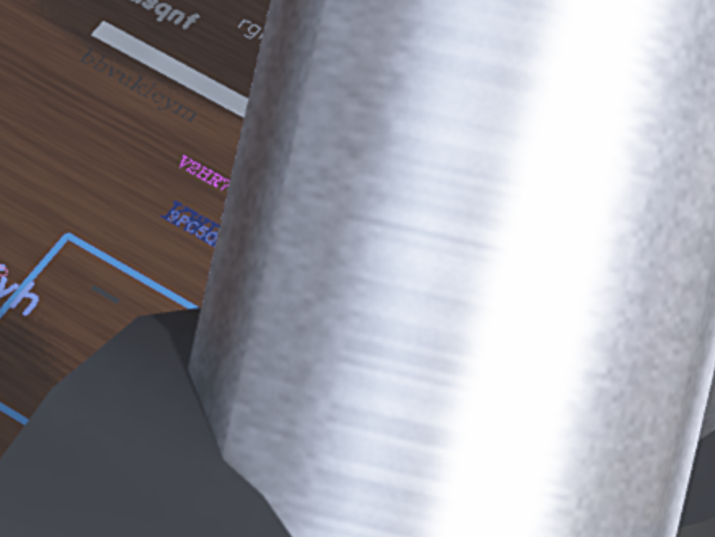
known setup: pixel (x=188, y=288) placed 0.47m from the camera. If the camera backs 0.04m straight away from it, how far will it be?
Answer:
0.51m
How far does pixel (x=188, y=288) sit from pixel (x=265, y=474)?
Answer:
About 0.273m
